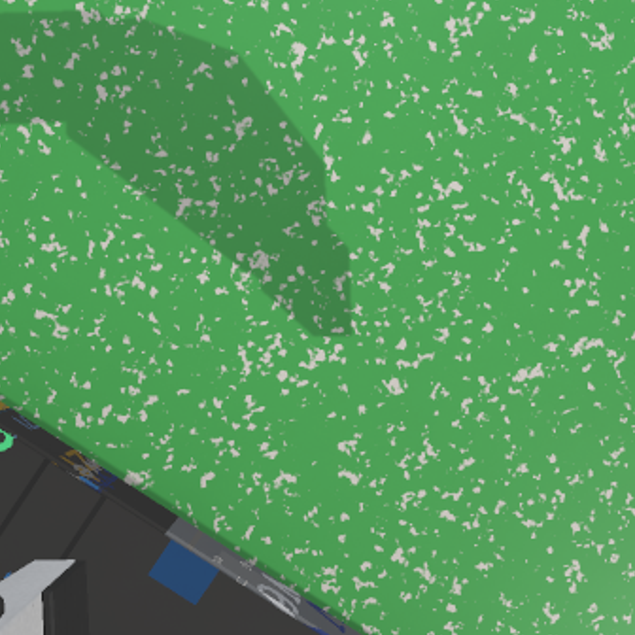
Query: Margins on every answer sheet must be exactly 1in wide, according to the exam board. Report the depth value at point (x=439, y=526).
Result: 8.3in
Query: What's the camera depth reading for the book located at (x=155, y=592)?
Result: 7.8in
